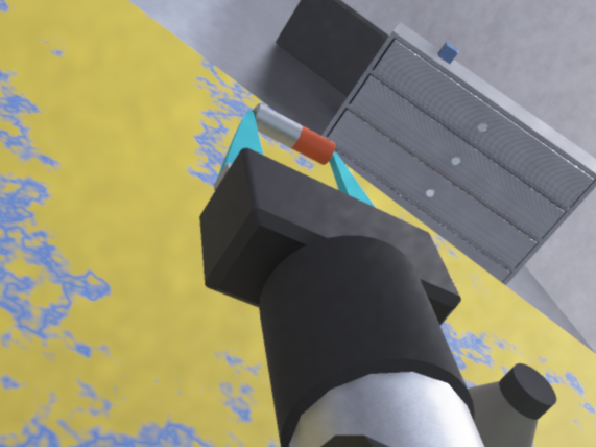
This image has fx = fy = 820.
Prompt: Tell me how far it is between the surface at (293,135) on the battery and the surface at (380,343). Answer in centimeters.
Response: 21 centimetres

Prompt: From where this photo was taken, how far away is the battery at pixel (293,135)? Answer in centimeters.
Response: 46 centimetres

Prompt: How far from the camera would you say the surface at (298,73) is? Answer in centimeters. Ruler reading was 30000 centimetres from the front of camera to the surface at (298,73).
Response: That 30000 centimetres doesn't fit this picture. I'd estimate 372 centimetres.

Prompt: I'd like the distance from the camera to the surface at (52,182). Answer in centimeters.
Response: 56 centimetres

